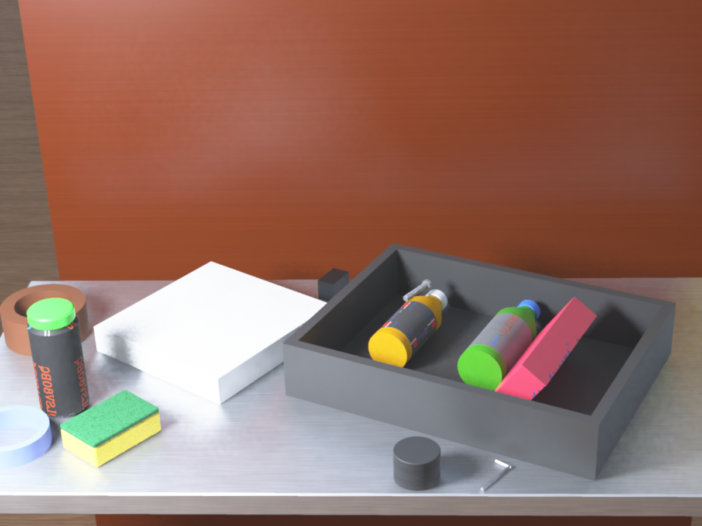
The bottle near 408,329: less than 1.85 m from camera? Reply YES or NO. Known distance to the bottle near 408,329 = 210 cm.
NO
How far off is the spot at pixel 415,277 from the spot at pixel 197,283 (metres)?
approximately 0.38 m
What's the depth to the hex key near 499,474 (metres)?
approximately 1.85 m
